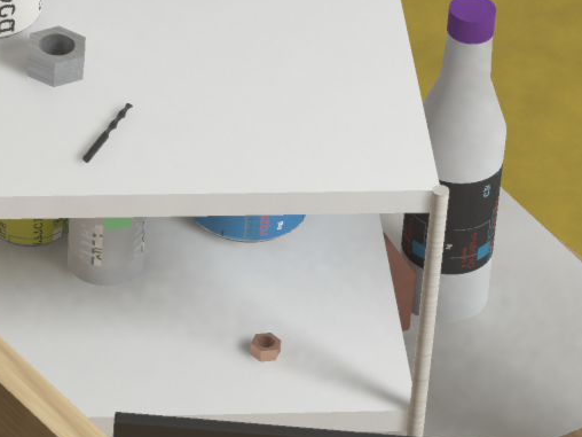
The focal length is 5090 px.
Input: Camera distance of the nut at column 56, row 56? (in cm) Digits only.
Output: 292
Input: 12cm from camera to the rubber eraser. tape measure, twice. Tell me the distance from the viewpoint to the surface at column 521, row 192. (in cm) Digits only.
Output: 464
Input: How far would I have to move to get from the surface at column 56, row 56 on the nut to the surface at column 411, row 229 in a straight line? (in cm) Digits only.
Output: 44
